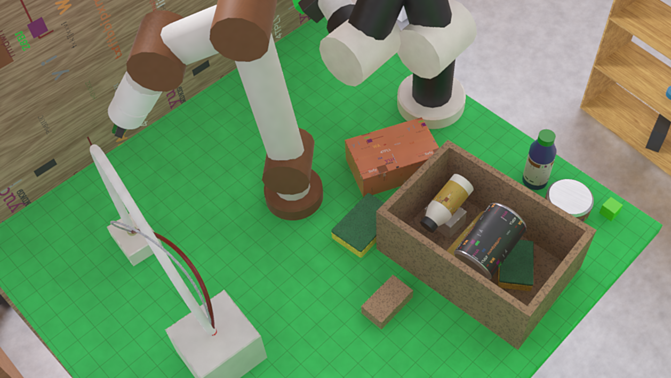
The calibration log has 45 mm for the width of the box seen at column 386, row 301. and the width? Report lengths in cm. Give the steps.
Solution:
True span = 4.5 cm (from the question)
No estimate is needed, so the answer is 4.5 cm.
